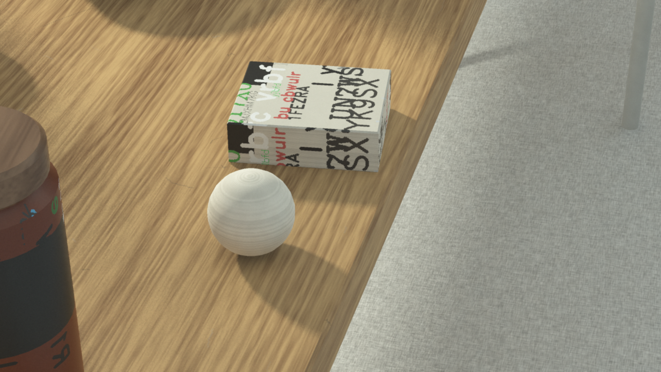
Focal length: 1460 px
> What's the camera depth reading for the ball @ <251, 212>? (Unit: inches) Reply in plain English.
Roughly 27.1 in.
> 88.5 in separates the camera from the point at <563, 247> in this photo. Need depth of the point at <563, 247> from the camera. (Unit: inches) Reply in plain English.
88.5 in, going by the figure you gave.
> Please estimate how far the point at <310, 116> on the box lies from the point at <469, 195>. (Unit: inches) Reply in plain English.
Straight line: 61.6 in.
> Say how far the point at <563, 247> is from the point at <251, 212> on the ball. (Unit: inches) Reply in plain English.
I get 62 in.
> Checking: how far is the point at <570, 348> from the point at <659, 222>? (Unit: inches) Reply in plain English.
I get 14 in.
